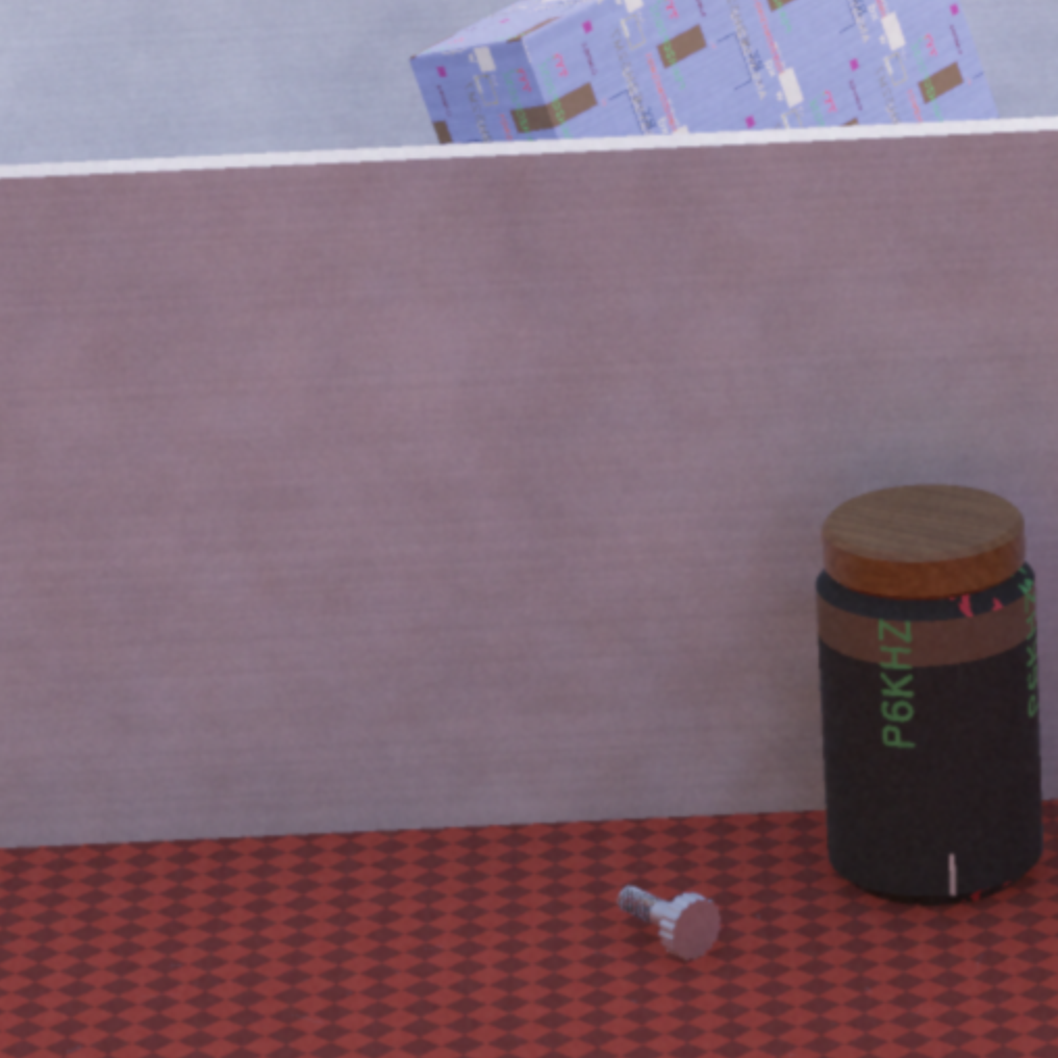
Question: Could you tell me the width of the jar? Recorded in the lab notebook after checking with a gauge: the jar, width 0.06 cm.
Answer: I think there's been a mix-up: it looks like 0.06 meters, not 0.06 cm.

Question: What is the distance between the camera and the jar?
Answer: 1.69 meters

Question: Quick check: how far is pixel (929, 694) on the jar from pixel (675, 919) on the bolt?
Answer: 0.1 meters

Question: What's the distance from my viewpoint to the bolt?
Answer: 1.69 meters

